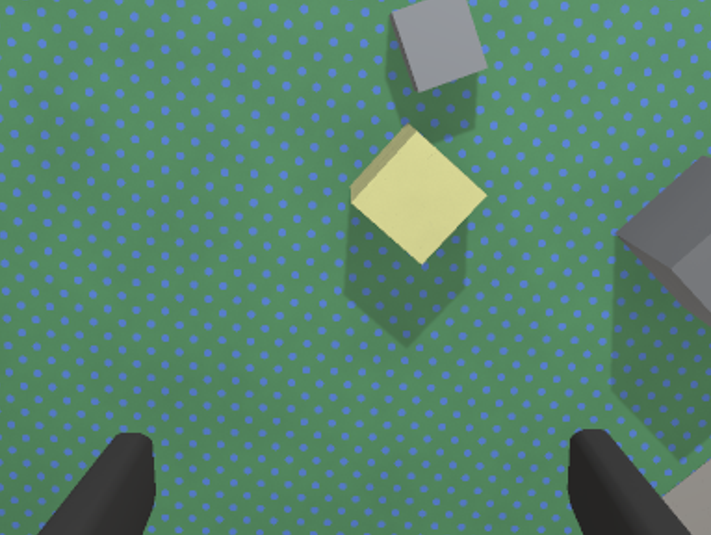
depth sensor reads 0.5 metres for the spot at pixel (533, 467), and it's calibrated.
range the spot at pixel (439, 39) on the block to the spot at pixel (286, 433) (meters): 0.28
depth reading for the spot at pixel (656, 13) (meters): 0.41
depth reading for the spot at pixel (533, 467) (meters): 0.5
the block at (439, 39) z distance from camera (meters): 0.39
